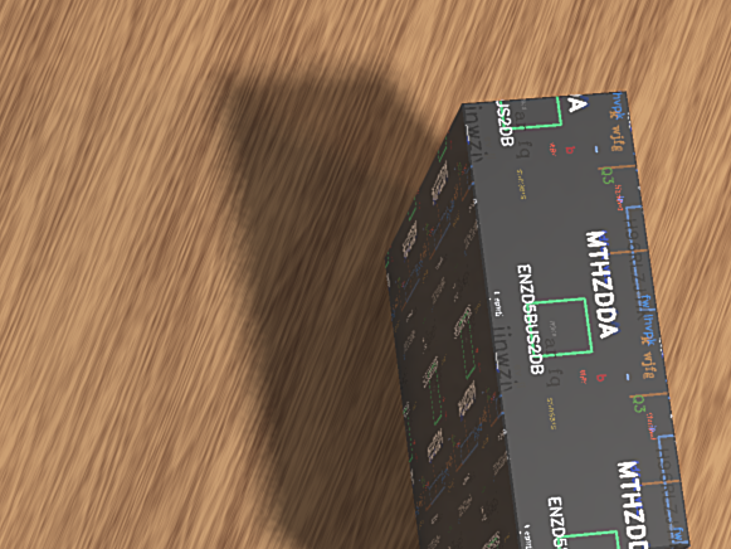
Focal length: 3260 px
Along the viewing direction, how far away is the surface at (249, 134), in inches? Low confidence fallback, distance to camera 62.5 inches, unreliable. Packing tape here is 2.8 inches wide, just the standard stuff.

53.6 inches

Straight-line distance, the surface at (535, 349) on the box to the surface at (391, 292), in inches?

8.7 inches

